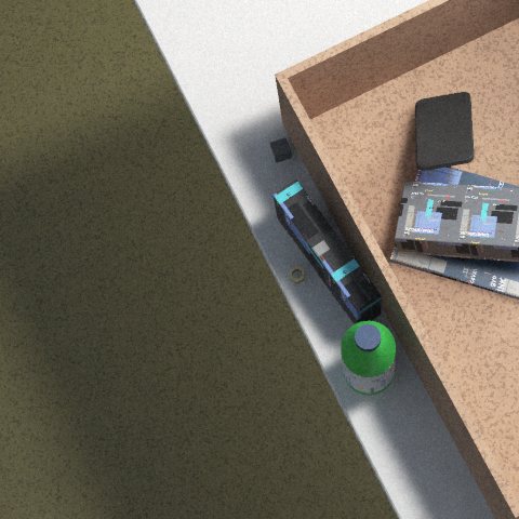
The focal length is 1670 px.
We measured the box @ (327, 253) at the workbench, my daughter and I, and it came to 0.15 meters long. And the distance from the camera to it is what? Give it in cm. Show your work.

Real size = 15.0 cm (as stated)
Opposite edges: (280, 189), (373, 318)
Size in pixels = sqrt((373 - 280)^2 + (318 - 189)^2) = 159 px
Depth = focal length * real size / size in pixels = 1670 * 15.0 / 159 = 157.5 cm
